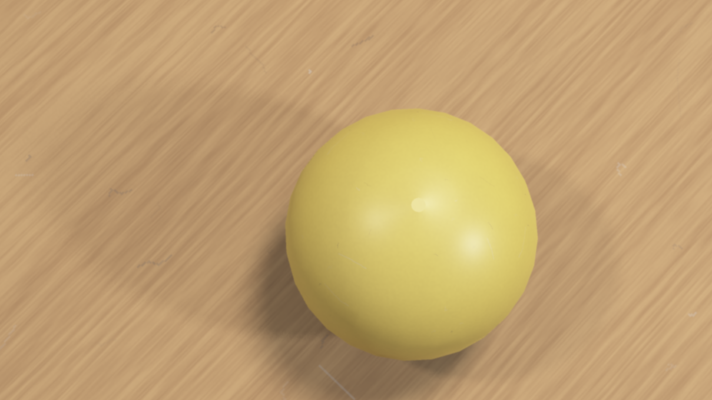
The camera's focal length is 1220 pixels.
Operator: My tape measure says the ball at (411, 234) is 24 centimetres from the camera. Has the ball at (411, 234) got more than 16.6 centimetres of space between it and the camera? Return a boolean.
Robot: True
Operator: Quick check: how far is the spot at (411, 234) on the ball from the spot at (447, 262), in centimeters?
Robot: 0.9
